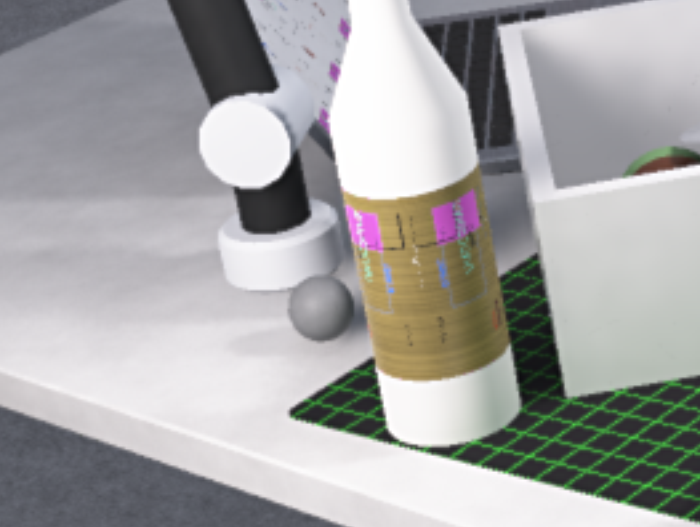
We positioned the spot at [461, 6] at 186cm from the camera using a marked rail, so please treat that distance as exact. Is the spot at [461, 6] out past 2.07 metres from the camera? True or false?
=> False.
